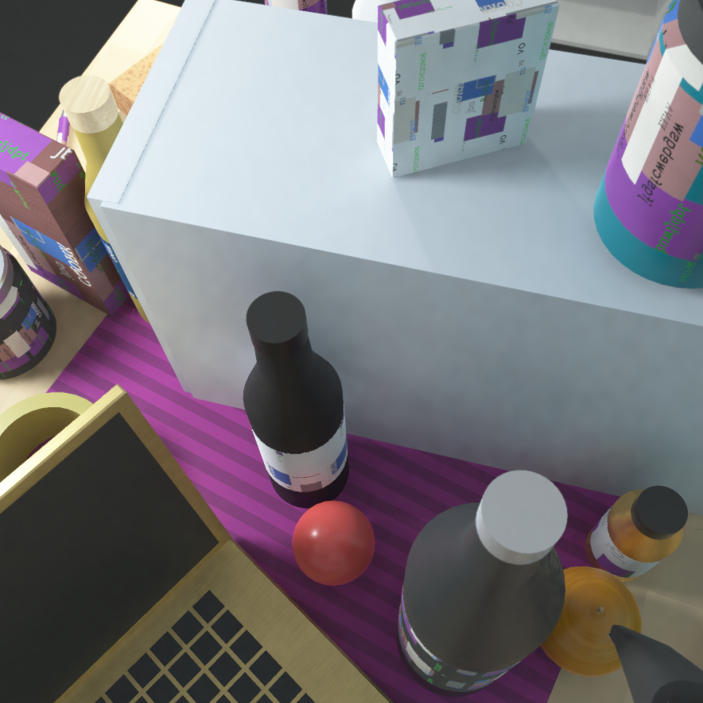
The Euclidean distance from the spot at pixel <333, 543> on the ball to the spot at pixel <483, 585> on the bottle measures 20.7 cm.
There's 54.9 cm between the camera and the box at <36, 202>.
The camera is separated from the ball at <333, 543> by 52.8 cm.
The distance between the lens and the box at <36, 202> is 54.9 cm.
